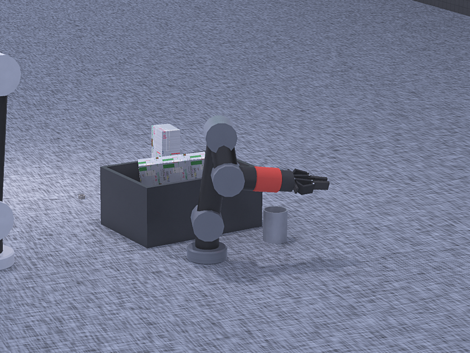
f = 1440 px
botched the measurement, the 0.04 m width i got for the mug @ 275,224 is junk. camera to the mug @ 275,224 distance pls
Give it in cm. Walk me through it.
Real size ≈ 6.6 cm
Edges: (263, 224), (287, 224)
Size in pixels = 287 − 263 = 24 px
Distance from the camera = focal length × real size / size in pixels = 1440 × 6.6 / 24 = 396.0 cm
